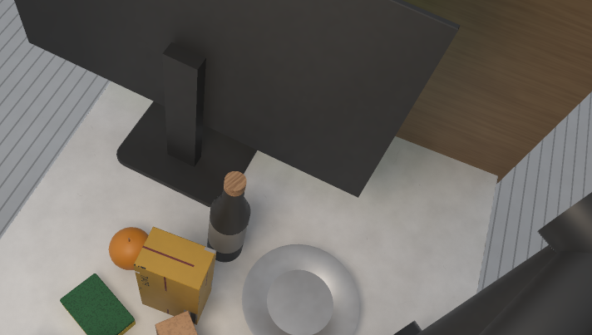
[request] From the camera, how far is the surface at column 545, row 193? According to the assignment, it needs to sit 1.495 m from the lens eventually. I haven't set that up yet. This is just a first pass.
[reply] 1.972 m
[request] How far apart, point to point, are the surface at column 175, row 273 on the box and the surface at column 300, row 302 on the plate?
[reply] 0.265 m
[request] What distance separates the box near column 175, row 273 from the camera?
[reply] 0.717 m
